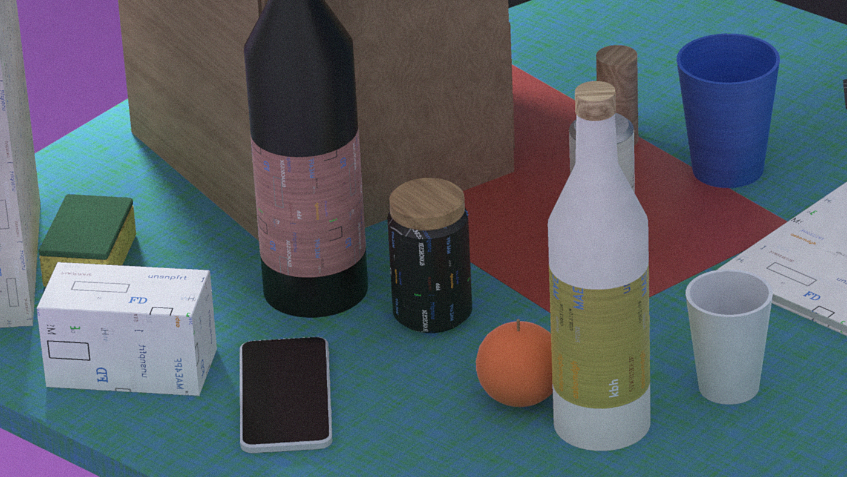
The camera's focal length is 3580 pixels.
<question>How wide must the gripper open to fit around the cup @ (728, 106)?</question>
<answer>The true width of the cup @ (728, 106) is 0.08 m.</answer>
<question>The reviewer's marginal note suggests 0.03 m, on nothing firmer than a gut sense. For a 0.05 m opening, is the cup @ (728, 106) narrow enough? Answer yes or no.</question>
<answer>No</answer>
